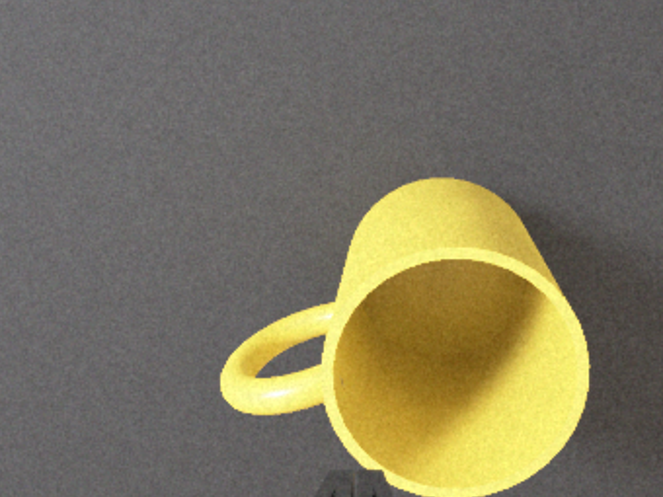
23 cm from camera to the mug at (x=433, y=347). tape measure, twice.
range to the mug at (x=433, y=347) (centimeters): 23
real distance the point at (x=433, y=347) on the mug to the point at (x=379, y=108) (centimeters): 6.8
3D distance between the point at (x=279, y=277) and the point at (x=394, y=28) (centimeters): 7.5
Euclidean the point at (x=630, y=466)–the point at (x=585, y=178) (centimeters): 8.7
